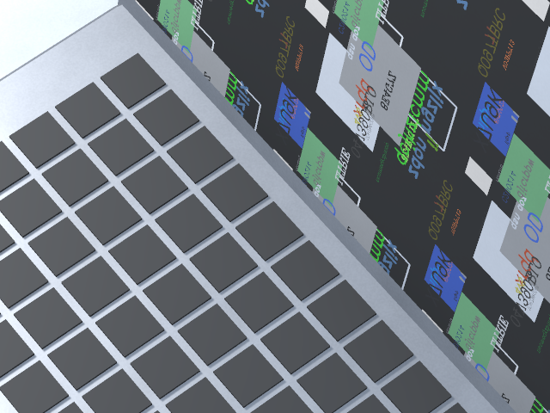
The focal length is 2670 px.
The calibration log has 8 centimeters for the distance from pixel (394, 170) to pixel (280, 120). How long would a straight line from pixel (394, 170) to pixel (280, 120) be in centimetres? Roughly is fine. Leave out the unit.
8
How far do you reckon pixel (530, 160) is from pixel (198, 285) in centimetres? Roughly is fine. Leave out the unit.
20
